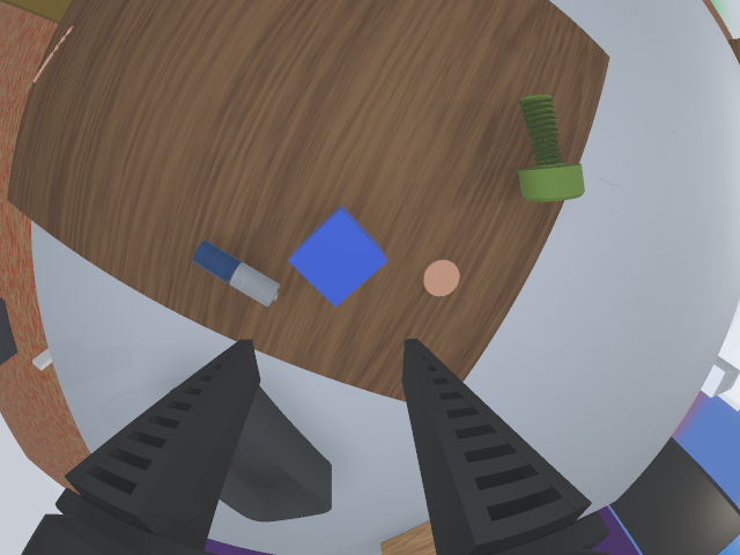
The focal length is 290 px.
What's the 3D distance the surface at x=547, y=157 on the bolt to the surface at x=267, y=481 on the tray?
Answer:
32.3 cm.
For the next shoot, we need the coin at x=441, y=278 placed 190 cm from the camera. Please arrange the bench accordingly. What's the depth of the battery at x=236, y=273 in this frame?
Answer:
14.1 cm.
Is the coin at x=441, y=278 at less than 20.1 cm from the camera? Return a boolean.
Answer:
True
